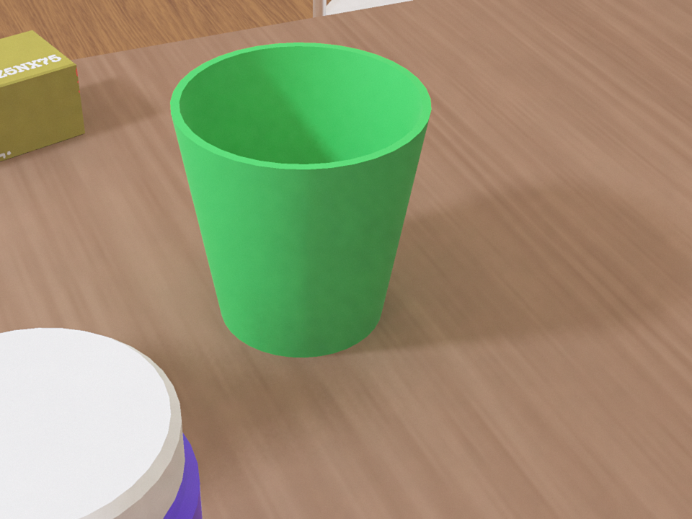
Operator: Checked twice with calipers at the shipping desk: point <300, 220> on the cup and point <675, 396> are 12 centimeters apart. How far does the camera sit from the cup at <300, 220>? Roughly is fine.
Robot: 31 centimeters
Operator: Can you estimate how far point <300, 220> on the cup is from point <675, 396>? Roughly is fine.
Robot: 12 centimeters
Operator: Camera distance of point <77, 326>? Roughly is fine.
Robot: 36 centimeters
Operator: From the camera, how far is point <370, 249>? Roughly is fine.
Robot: 33 centimeters
